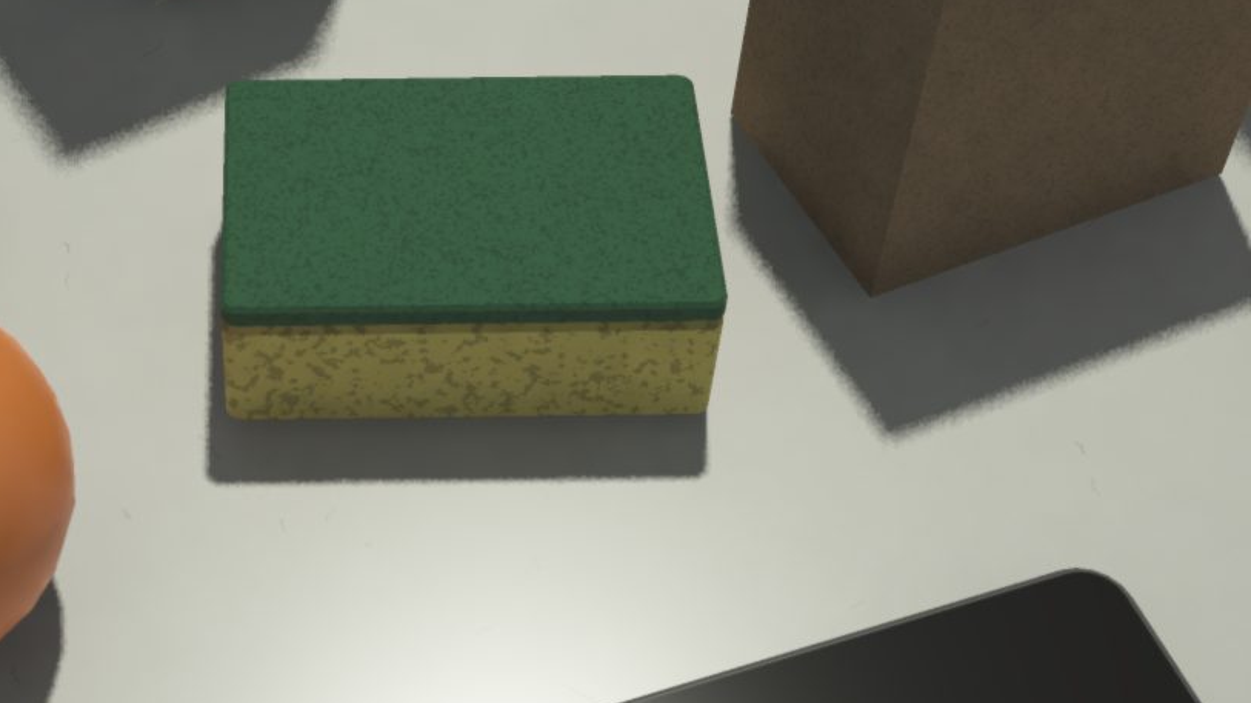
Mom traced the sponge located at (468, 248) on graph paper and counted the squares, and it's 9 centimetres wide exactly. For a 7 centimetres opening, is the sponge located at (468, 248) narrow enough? no
